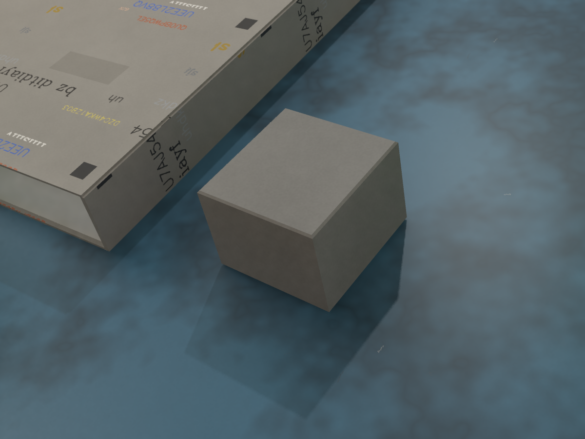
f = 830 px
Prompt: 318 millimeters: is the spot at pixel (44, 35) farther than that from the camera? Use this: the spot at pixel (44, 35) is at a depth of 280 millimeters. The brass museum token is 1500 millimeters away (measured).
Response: no

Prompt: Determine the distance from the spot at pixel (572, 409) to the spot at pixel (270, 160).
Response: 89 millimeters

